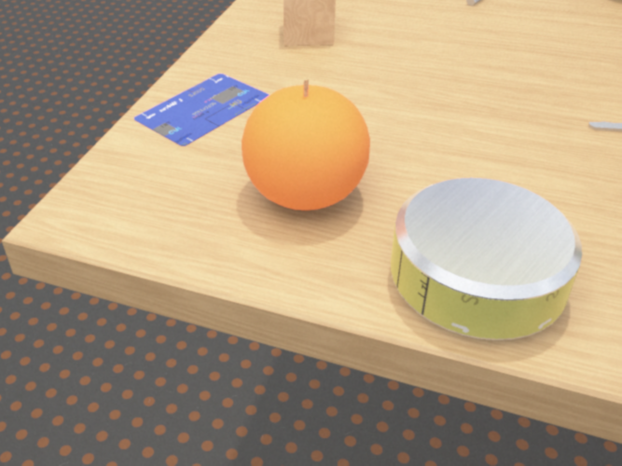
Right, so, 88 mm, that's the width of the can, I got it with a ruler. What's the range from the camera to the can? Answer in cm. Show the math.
Physical span = 8.8 cm (from the question)
Opposite edges: (394, 236), (574, 281)
Apparent span = sqrt((574 - 394)^2 + (281 - 236)^2) = 186 px
Focal length ≈ 680 px
Distance = focal length * physical span / apparent span = 680 * 8.8 / 186 = 32.2 cm
